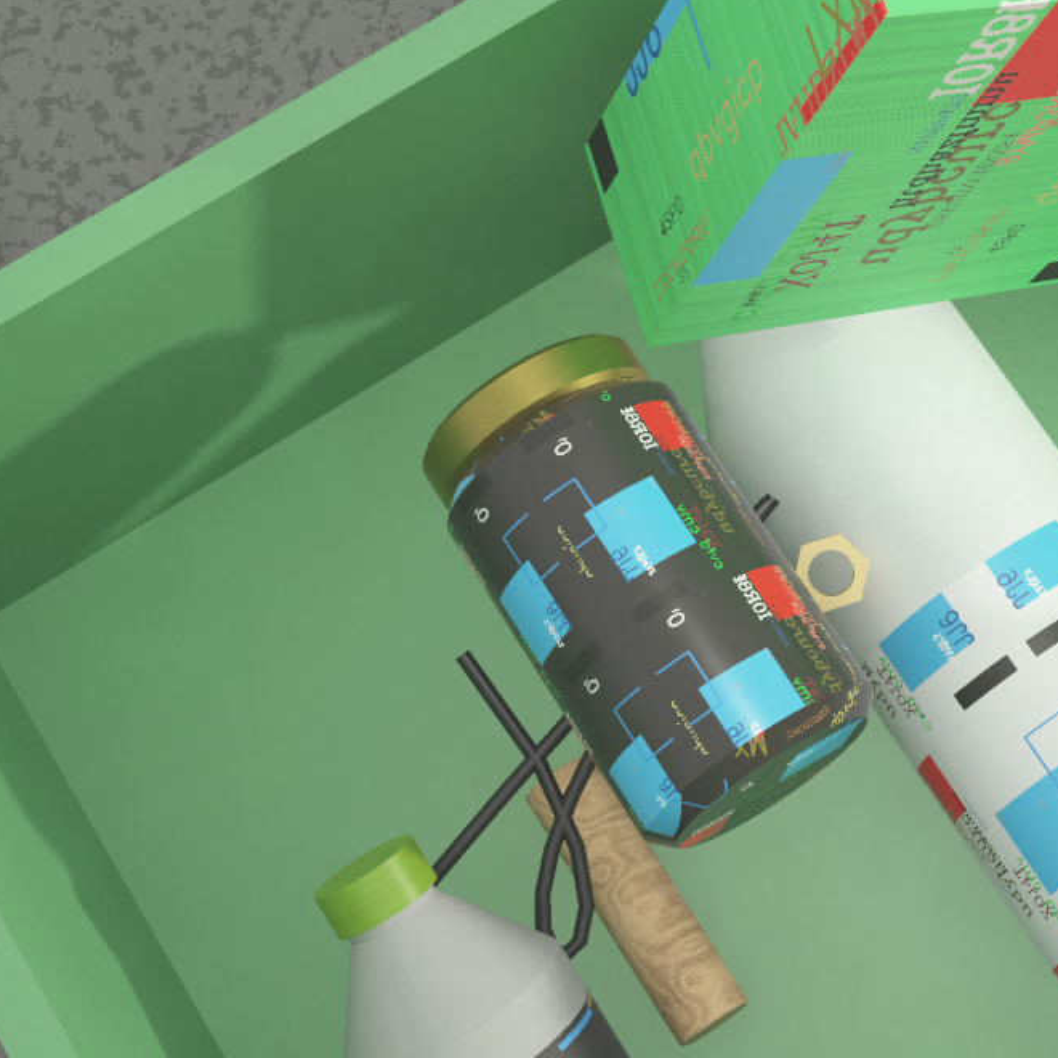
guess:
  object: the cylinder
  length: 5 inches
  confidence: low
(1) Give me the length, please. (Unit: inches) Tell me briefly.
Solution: Around 3 inches long.
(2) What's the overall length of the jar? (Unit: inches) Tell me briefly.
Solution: I make the jar about 5 inches.
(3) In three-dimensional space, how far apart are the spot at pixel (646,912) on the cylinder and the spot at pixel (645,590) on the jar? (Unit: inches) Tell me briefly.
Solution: Close to 5 inches.
